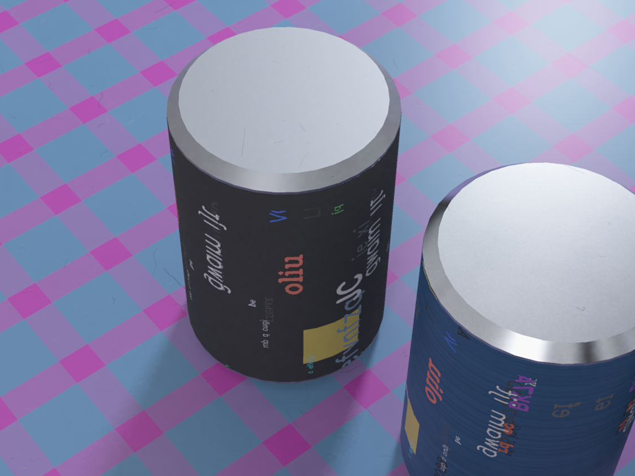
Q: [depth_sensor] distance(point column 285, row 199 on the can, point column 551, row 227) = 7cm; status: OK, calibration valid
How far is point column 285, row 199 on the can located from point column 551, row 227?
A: 7cm
